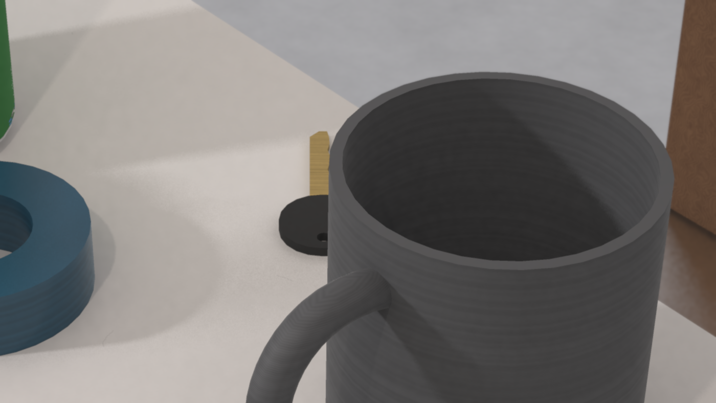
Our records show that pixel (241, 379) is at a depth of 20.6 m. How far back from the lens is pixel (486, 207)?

20.4 inches

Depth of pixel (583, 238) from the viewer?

20.1 inches

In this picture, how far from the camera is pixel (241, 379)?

It looks closer to 20.6 inches, so I'd double-check that 20.6 m.

